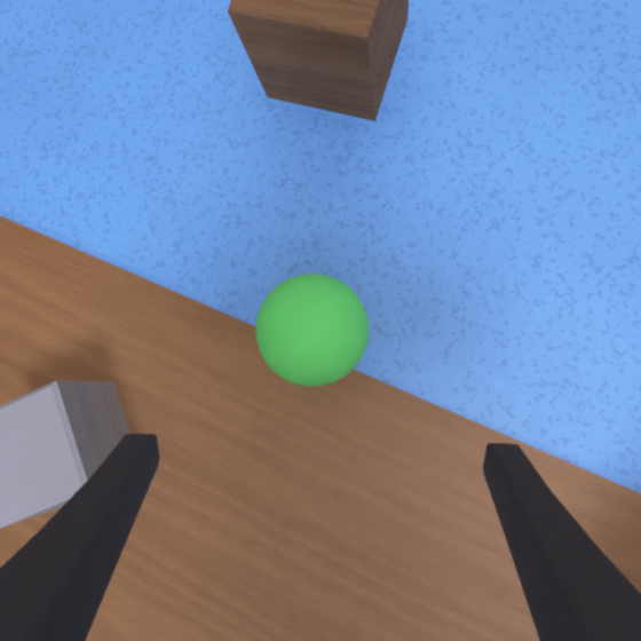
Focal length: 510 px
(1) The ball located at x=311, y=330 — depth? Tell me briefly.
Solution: Looks like 6.4 inches.
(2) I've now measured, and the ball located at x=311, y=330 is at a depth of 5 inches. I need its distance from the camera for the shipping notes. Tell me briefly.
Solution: 5 inches from the camera.
